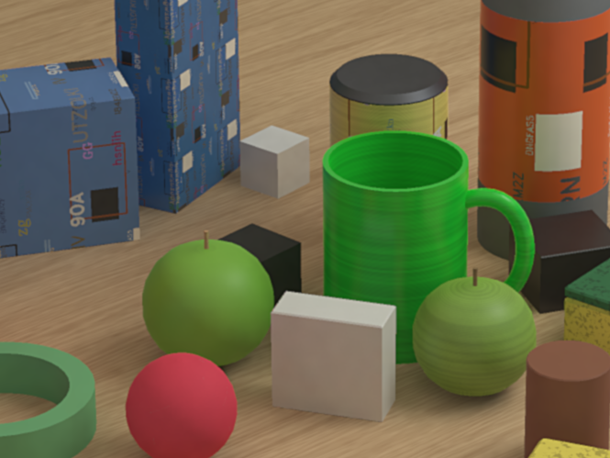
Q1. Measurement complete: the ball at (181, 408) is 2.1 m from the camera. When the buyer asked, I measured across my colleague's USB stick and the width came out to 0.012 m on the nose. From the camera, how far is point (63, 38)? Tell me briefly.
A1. Depth: 2.83 m.

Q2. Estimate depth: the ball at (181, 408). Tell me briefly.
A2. You said it's 2.1 m.

